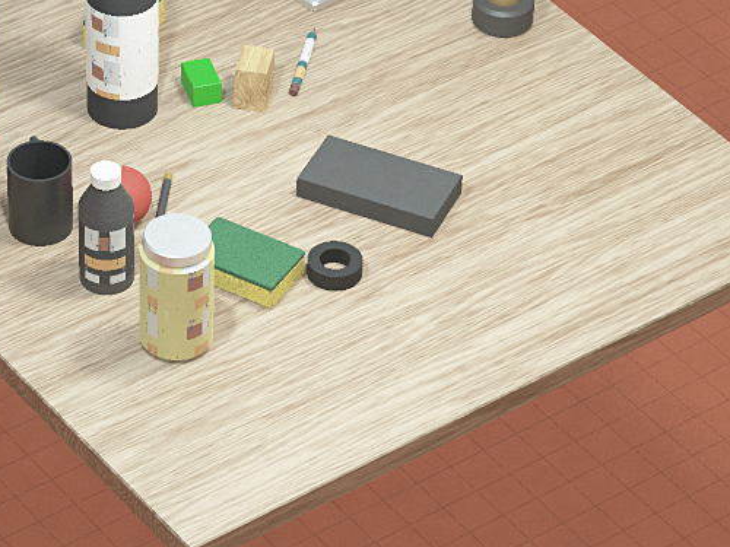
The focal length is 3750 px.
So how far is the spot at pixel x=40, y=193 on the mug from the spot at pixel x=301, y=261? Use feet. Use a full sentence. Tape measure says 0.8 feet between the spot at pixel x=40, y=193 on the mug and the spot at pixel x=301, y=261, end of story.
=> Between the spot at pixel x=40, y=193 on the mug and the spot at pixel x=301, y=261, the distance is 0.8 feet.
